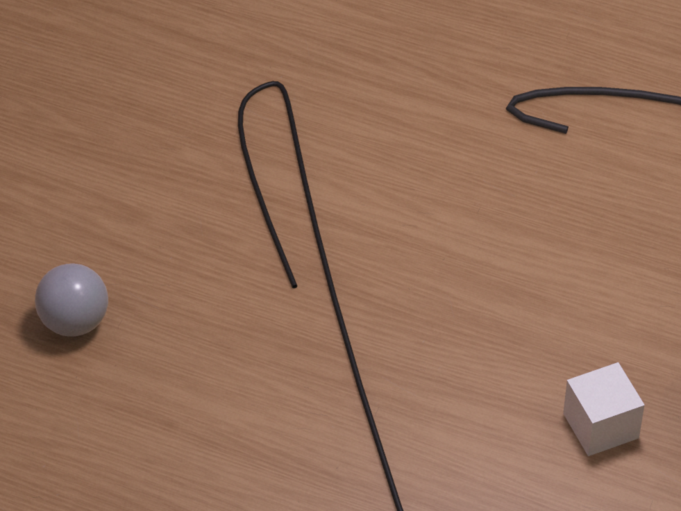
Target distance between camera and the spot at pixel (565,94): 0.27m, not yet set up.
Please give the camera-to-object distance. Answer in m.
roughly 1.45m
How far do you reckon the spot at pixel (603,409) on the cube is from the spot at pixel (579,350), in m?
roughly 0.07m
